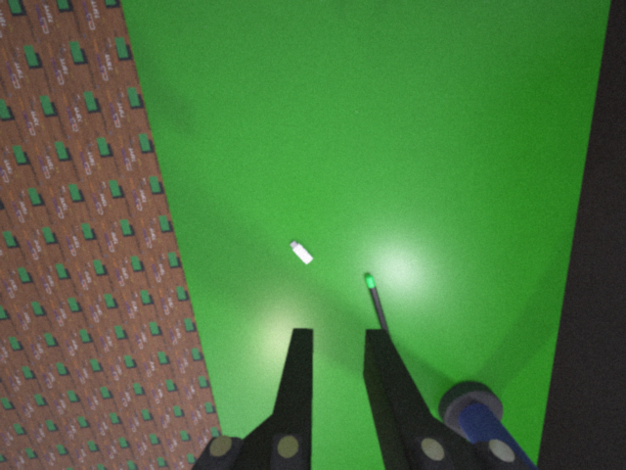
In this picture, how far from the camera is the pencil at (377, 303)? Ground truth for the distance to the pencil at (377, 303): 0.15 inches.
That 0.15 inches doesn't fit this picture. I'd estimate 12.7 inches.
